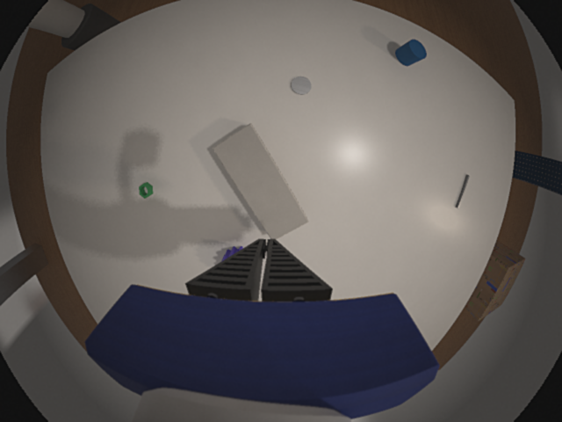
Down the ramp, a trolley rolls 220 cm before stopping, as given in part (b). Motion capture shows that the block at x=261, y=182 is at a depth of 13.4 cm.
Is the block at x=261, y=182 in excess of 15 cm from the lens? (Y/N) N
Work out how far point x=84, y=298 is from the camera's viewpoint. roughly 19.9 cm
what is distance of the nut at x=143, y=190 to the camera roughly 14.6 cm
